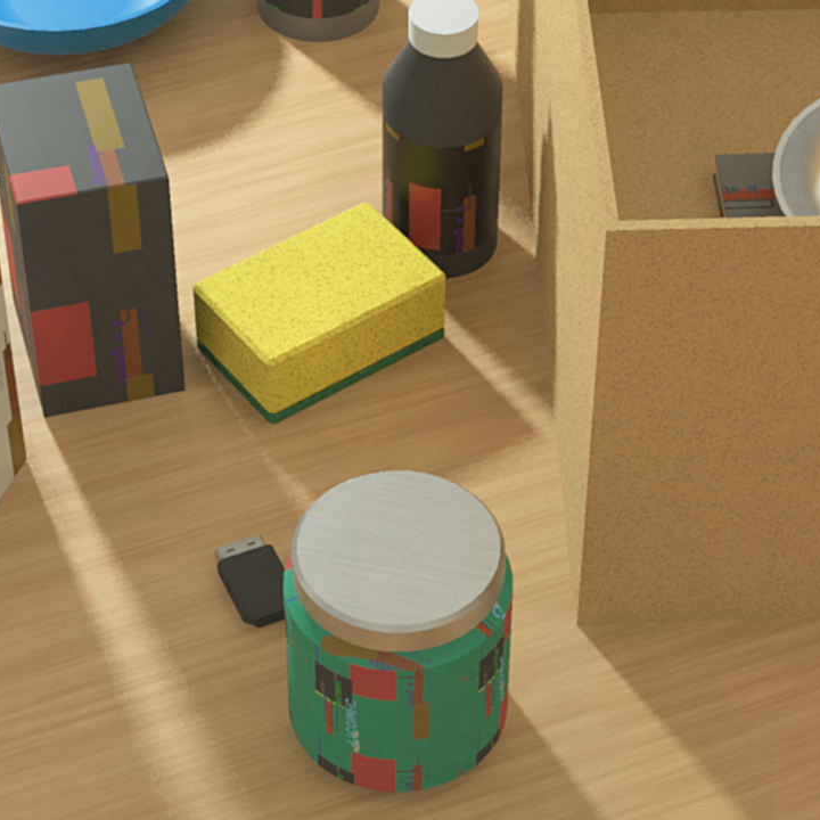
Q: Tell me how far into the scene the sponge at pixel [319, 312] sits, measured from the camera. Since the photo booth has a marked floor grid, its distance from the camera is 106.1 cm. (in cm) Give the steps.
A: Depth ≈ 106.1 cm (your figure)
No estimate is needed, so the answer is 106.1 cm.
